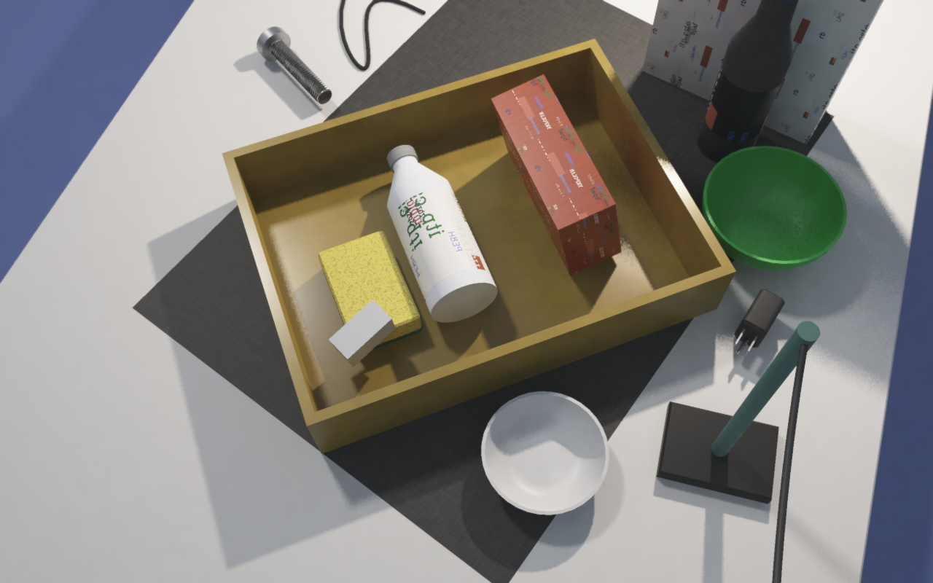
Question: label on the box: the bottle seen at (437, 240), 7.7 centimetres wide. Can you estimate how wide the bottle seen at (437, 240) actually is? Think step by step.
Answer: True span = 7.7 cm (given)
Answer: 7.7 cm
